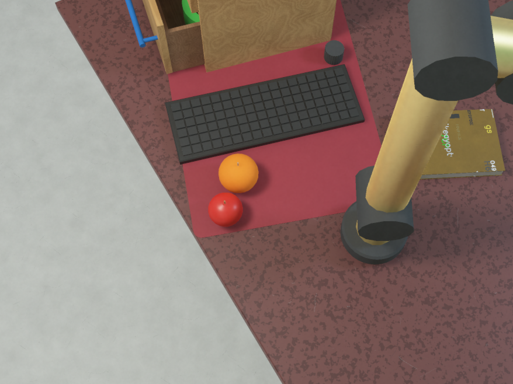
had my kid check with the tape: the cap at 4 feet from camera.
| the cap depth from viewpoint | 4 feet |
